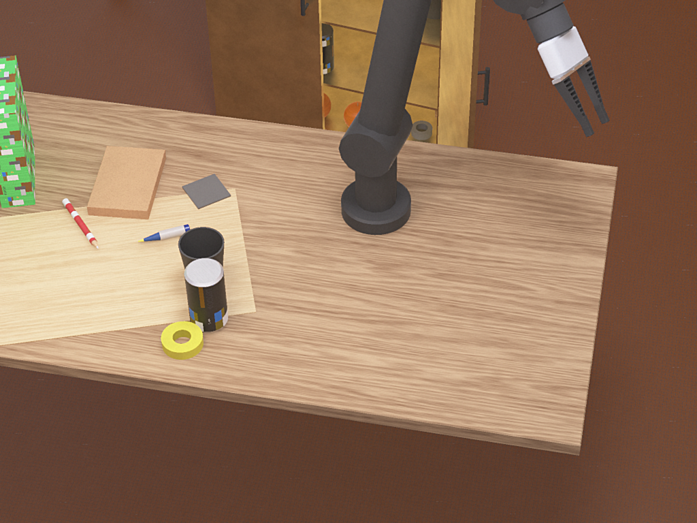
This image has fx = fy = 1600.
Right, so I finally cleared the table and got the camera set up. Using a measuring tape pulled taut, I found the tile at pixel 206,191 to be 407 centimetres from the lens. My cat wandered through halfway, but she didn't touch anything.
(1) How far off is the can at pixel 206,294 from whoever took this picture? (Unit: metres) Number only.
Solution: 3.64
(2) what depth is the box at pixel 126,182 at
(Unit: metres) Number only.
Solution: 4.06
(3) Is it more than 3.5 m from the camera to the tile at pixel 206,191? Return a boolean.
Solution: True
